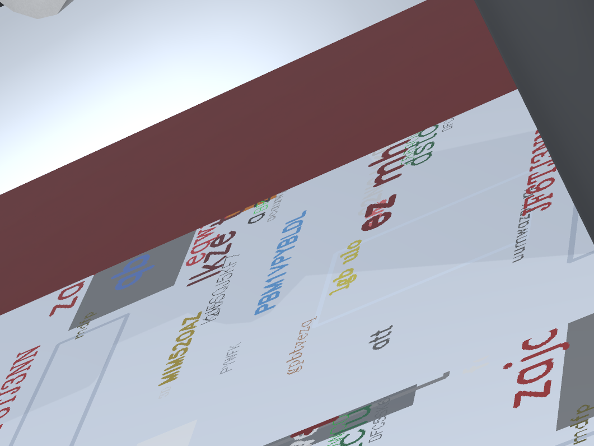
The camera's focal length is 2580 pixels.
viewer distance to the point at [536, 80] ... 62.1 cm.
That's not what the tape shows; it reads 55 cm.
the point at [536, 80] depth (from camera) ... 55 cm.
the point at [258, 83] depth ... 458.7 cm.
